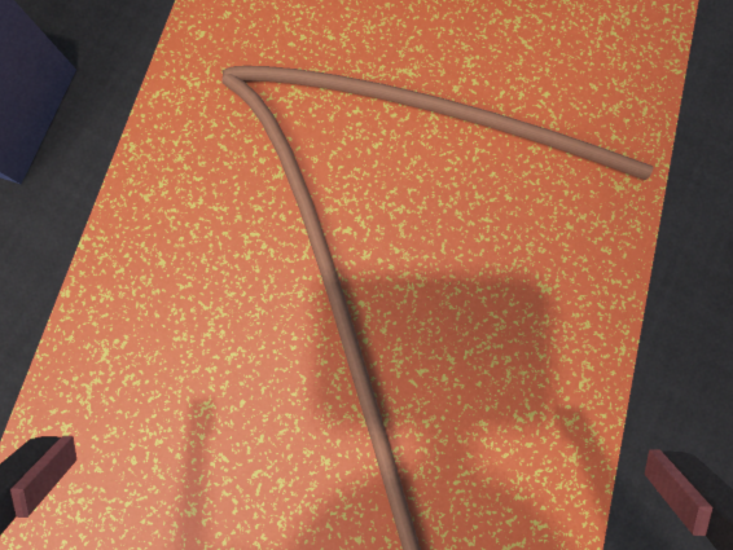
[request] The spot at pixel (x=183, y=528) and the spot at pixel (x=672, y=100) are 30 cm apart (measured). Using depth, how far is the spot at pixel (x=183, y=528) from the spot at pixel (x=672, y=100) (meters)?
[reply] It's 0.3 m, as stated.
